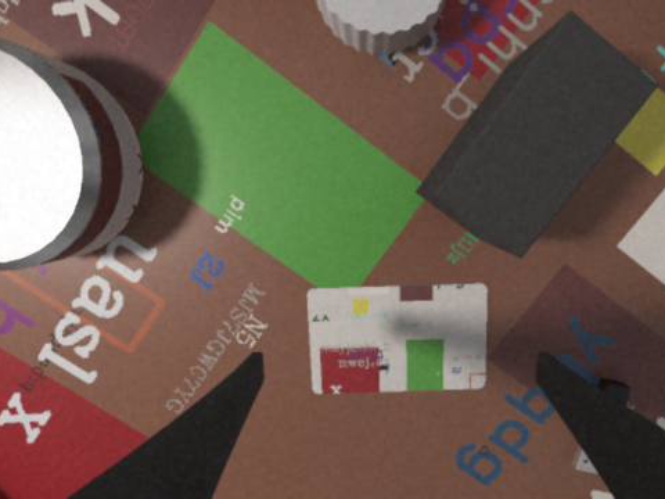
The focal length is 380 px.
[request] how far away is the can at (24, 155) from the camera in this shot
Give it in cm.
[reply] 14.6
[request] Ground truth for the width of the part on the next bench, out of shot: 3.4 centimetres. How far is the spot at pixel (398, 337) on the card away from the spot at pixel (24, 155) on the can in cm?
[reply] 16.3
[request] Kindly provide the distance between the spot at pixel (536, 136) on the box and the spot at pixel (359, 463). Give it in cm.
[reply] 17.5
